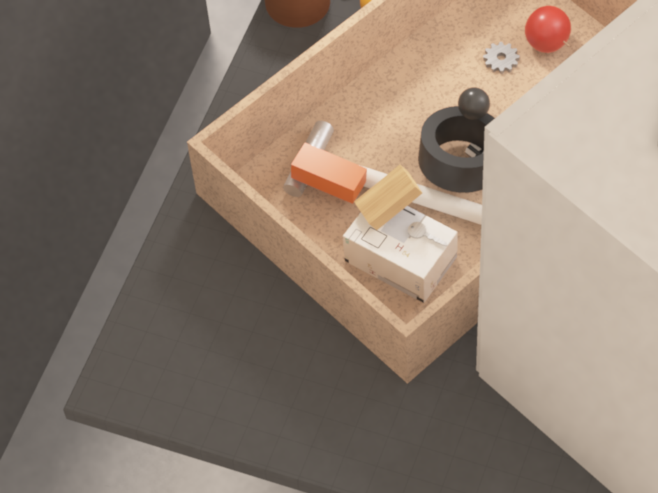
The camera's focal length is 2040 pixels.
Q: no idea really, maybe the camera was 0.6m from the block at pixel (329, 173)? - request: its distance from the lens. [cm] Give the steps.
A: Physical size ≈ 4.9 cm
Edge pixels: (321, 189), (335, 155)
Size in the image = √((335 - 321)² + (189 - 155)²) = 37 px
Depth = focal length · physical size / size in the image = 2040 · 4.9 / 37 = 270.2 cm
